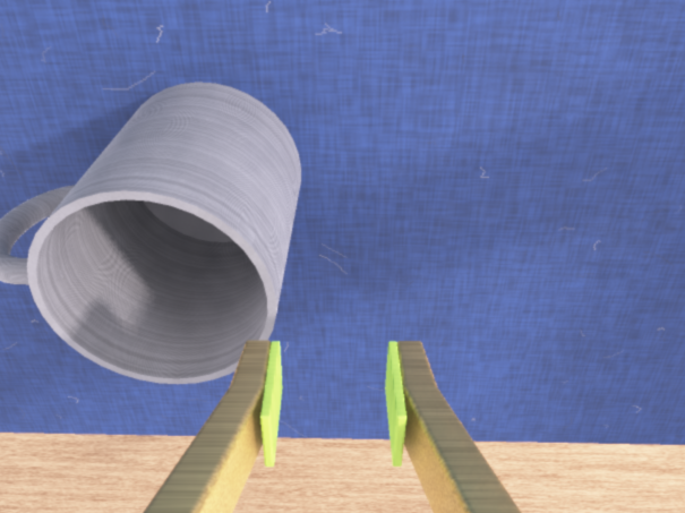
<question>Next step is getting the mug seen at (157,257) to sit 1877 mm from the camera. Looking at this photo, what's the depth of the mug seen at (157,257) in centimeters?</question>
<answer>About 27.6 cm.</answer>
